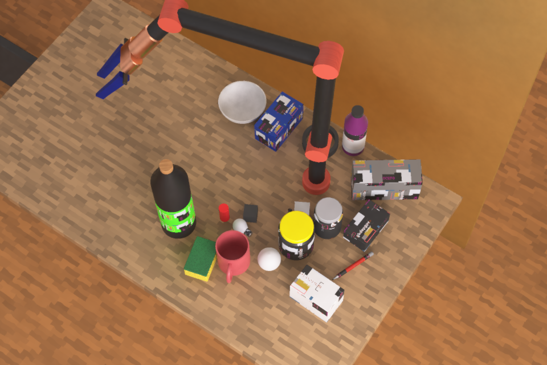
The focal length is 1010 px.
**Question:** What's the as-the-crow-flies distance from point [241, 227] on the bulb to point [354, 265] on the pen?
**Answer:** ~0.29 m.

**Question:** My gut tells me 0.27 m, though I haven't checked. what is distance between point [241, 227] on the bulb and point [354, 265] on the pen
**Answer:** ~0.29 m.

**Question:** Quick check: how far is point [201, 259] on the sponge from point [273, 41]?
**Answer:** ~0.62 m.

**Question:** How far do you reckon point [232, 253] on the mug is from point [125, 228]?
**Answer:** ~0.28 m.

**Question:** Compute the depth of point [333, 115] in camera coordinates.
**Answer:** ~3.19 m.

